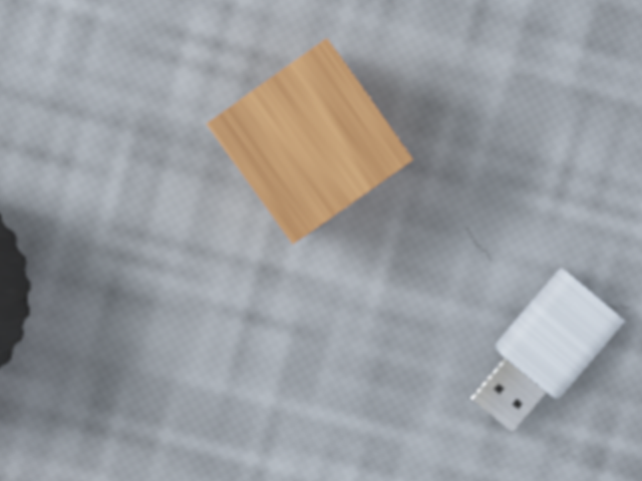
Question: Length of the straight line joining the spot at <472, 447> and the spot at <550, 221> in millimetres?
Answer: 54 mm

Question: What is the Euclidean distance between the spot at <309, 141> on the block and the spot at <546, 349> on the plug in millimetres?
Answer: 70 mm

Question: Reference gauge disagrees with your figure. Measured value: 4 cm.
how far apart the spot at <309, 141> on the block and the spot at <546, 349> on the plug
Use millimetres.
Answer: 40 mm

